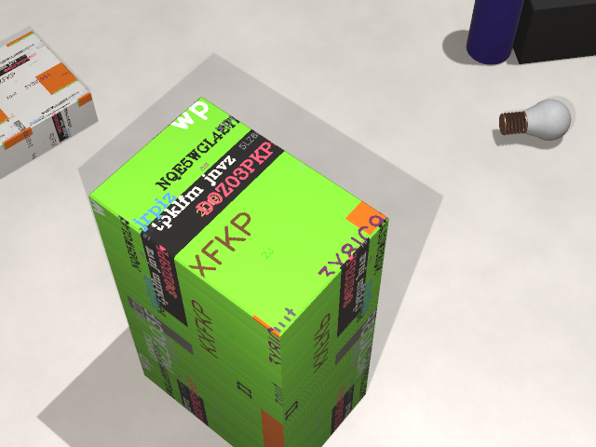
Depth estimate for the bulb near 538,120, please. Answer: 0.592 meters
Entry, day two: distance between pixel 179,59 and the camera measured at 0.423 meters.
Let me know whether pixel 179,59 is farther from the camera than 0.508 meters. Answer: no
